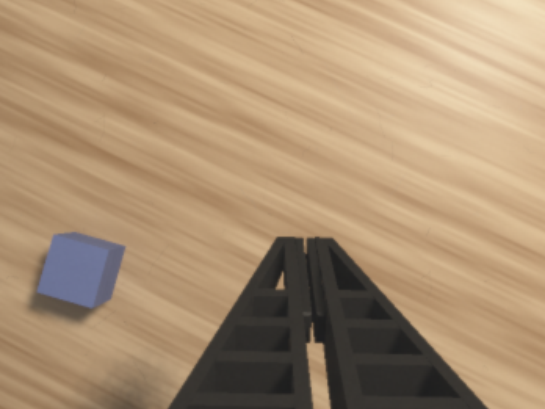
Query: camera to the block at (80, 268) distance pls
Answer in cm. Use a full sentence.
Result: The block at (80, 268) has a depth from the camera of 27.6 centimetres.
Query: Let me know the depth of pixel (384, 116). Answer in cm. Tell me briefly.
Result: The distance between the lens and pixel (384, 116) is 29.6 centimetres.
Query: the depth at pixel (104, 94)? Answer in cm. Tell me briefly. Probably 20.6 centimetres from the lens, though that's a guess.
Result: Pixel (104, 94) sits 30.3 centimetres from the camera.
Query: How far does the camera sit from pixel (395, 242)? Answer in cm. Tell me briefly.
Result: The z-distance from the camera to pixel (395, 242) is 29.6 centimetres.
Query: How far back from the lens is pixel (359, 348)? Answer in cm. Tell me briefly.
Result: The camera sees pixel (359, 348) at a depth of 11.7 centimetres.
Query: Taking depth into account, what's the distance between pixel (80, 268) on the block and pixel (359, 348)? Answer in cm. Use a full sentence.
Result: A straight line from pixel (80, 268) on the block to pixel (359, 348) would be 18.9 centimetres long.
